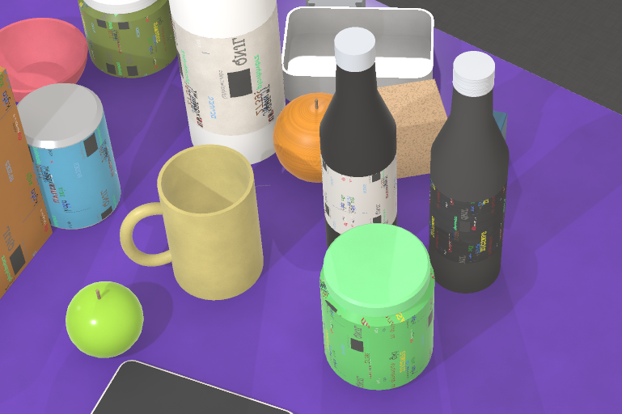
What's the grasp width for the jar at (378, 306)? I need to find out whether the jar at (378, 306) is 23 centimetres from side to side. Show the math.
Distance from the camera ~ 106.3 cm
Edges: (321, 306), (433, 306)
Size in the image = 433 - 321 = 112 px
Focal length ~ 1430 px
Actual size = distance from the camera * size in the image / focal length = 106.3 * 112 / 1430 = 8.3 cm
